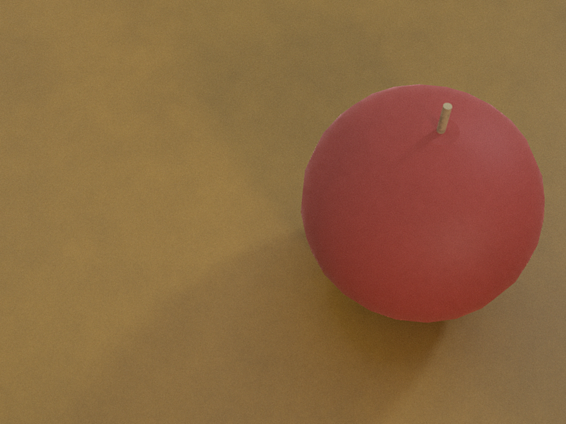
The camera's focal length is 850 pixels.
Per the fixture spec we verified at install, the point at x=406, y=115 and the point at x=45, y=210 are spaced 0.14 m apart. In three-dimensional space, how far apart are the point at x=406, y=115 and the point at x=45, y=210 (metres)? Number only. 0.14
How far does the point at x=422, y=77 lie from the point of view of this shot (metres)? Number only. 0.357
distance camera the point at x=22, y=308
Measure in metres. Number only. 0.286
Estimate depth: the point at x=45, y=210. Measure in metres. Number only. 0.31
